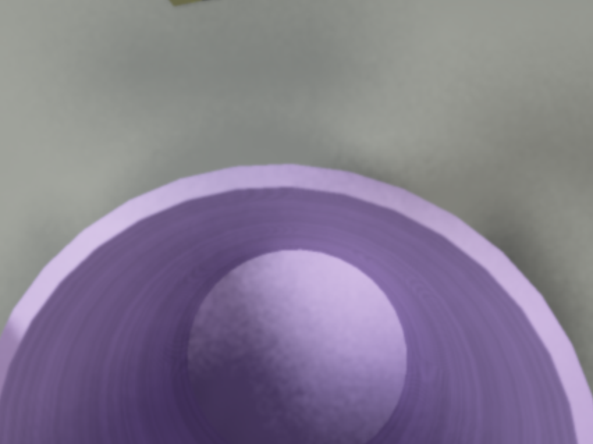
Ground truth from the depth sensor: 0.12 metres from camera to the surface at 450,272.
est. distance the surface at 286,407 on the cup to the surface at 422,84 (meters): 0.09
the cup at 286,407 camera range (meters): 0.19
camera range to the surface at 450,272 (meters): 0.12
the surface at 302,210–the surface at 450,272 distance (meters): 0.03
